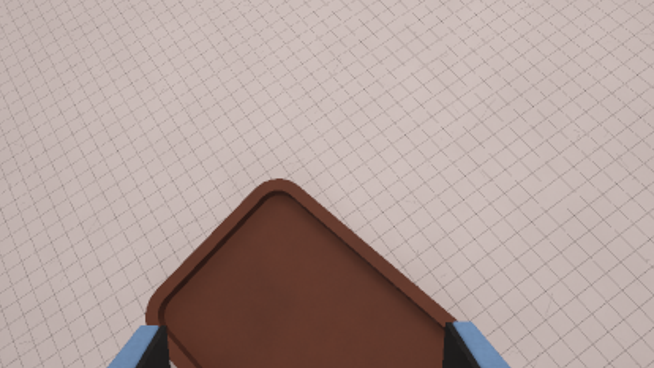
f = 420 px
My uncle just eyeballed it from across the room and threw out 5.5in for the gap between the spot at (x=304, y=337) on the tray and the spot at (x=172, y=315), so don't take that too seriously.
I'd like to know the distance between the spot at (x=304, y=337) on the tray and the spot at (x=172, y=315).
2.4in

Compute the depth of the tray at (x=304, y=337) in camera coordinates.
7.2in

